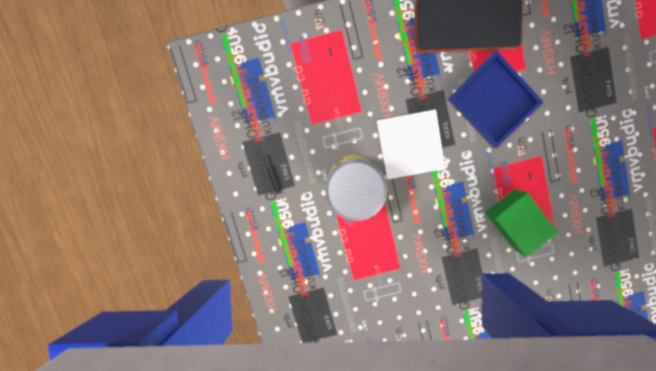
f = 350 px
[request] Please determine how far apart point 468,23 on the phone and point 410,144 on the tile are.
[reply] 6.7 in
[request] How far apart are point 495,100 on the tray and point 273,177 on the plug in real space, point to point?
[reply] 12.5 in
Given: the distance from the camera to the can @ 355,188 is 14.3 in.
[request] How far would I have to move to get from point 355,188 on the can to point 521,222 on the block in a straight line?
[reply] 9.7 in
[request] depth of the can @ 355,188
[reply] 14.3 in
